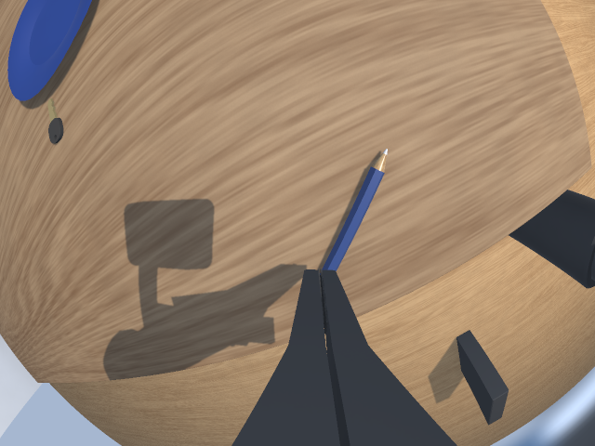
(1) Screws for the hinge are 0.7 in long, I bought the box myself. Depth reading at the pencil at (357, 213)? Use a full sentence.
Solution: The pencil at (357, 213) sits 5.1 in from the camera.
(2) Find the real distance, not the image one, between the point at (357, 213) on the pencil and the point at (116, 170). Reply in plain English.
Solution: Straight-line distance, the point at (357, 213) on the pencil to the point at (116, 170): 6.1 in.
